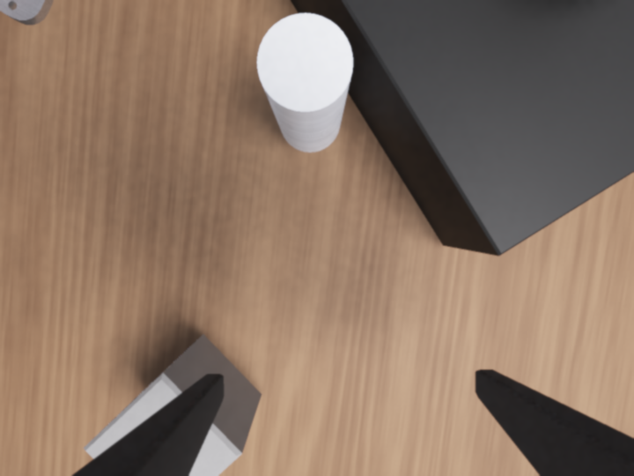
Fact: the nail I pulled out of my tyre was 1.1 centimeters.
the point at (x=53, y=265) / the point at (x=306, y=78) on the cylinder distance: 15.1 centimeters
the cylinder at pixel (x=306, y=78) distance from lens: 9.2 centimeters
